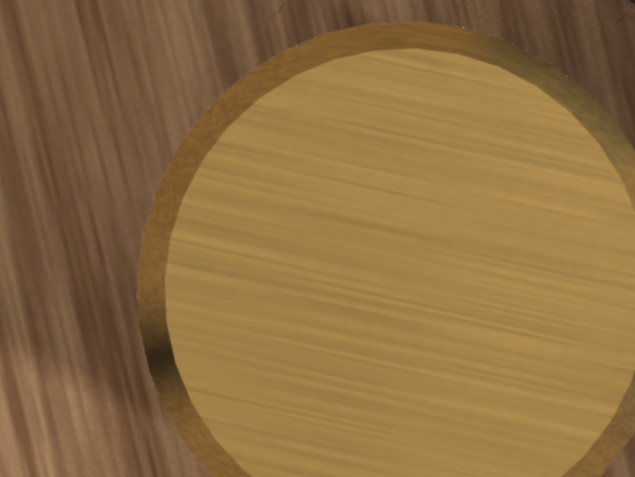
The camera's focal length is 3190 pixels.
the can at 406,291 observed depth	43.5 centimetres.
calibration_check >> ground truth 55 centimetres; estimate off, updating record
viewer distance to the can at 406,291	55 centimetres.
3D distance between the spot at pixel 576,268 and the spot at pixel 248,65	15.8 centimetres.
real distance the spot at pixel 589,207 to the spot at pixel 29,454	18.4 centimetres.
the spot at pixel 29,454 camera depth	68.9 centimetres.
